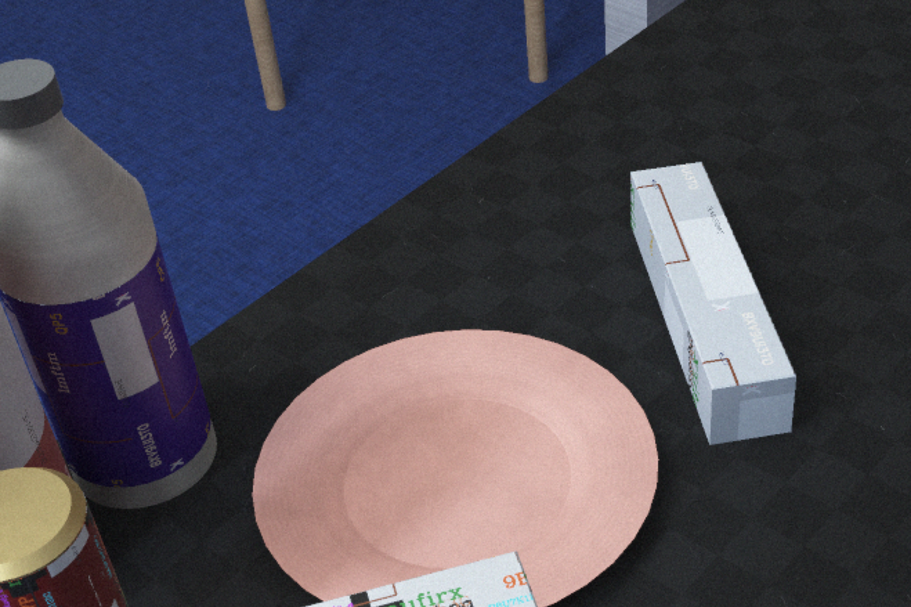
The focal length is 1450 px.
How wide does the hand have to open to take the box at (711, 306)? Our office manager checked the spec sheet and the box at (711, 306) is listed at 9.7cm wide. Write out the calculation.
Real size = 9.7 cm (as stated)
Answer: 9.7 cm
